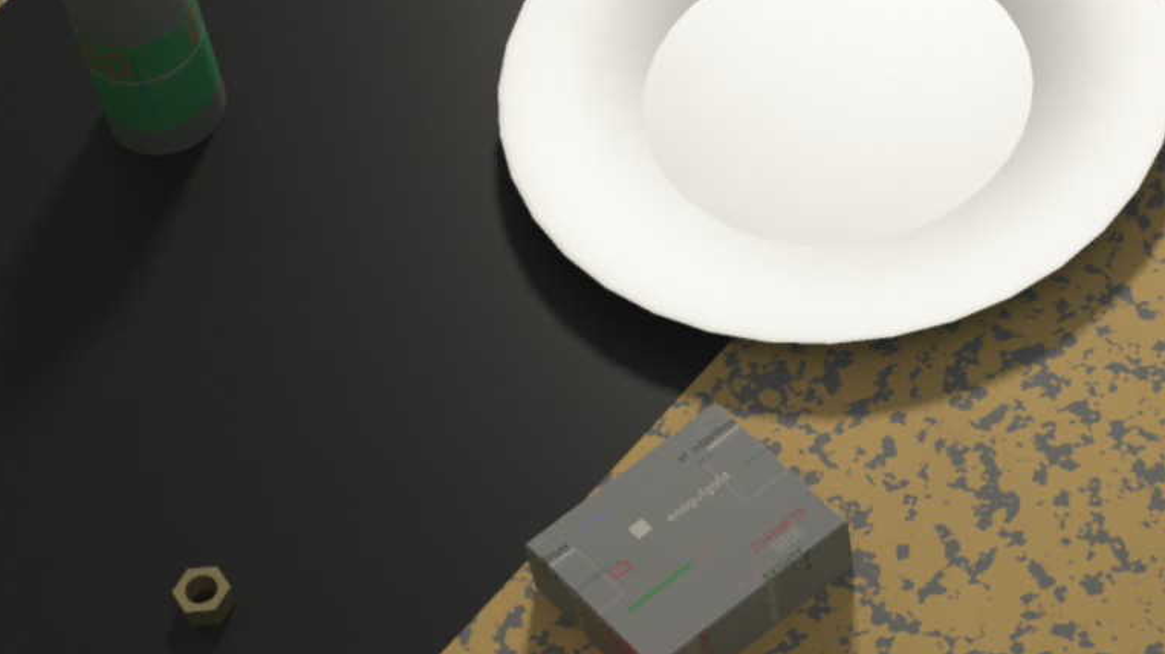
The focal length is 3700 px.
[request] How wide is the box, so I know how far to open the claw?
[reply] Roughly 0.1 m
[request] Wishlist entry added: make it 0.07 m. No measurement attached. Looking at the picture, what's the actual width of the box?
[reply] Roughly 0.1 m
